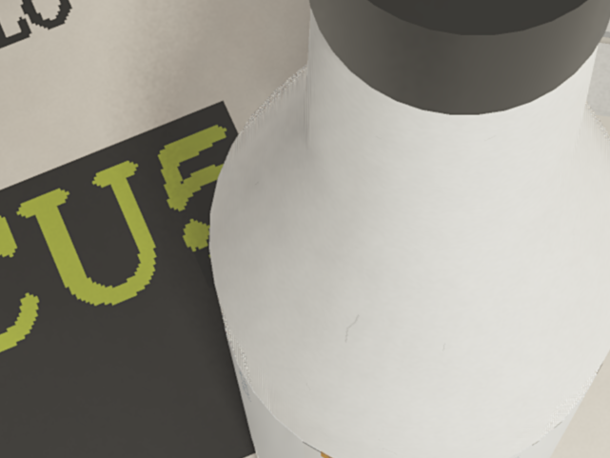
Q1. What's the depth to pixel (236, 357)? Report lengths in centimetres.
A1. I'd estimate 25.2 cm.

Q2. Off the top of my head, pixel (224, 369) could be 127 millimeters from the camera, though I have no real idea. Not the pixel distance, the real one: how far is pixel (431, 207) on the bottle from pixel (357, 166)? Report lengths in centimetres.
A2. Just about 0.9 cm.

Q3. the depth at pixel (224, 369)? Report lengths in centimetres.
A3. Estimated at 37.3 cm.

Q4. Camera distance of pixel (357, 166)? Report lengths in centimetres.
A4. Around 18.2 cm.

